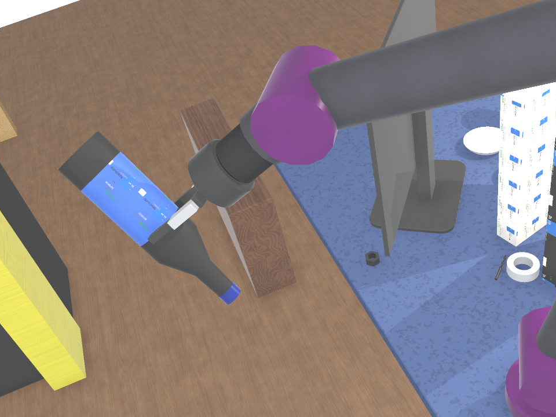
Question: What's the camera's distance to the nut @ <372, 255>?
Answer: 120.7 cm.

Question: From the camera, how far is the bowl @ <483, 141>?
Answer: 139.5 cm.

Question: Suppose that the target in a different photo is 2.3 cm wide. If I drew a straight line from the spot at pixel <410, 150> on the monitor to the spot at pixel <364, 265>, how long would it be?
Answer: 23.5 cm.

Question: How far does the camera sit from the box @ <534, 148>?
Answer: 103.1 cm.

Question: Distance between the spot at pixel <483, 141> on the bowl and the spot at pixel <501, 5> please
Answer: 231.1 cm.

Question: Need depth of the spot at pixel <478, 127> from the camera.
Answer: 140.4 cm.

